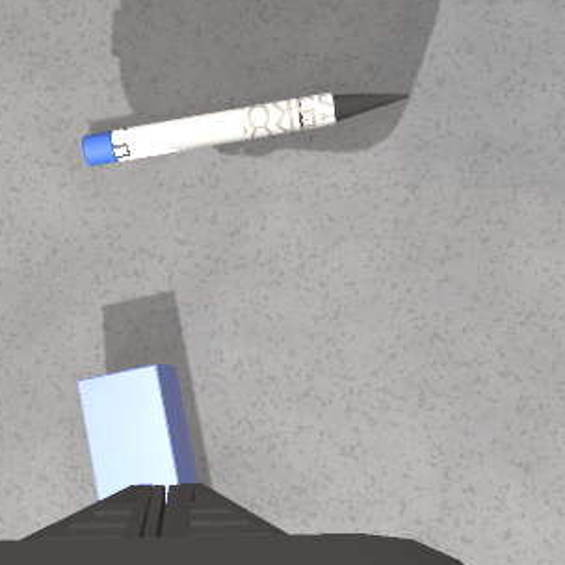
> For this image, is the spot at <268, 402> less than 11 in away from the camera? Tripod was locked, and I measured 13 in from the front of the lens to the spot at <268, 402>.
nope
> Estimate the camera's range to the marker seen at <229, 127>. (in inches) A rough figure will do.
13
